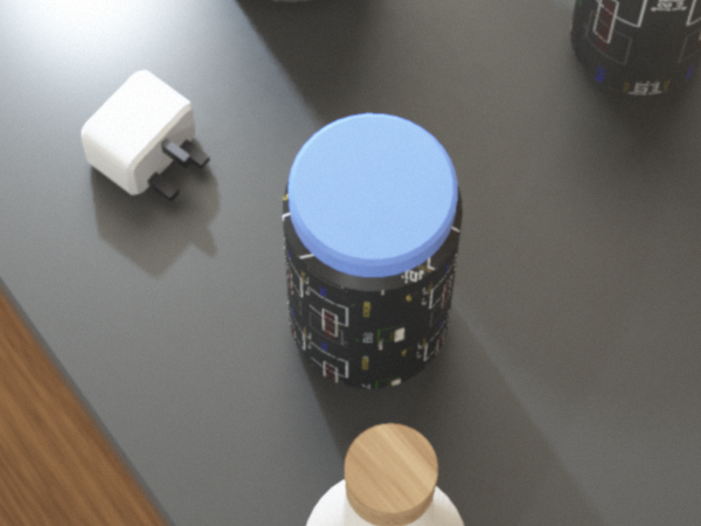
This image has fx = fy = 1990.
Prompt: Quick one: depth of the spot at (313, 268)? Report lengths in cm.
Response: About 79cm

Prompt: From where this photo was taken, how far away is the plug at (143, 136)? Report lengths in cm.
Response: About 91cm

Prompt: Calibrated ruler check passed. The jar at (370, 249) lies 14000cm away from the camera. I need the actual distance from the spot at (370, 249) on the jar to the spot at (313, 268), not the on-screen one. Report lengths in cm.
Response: About 3cm

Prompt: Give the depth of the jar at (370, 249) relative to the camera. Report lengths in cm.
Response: 14000cm can't be right. It looks like about 77cm.

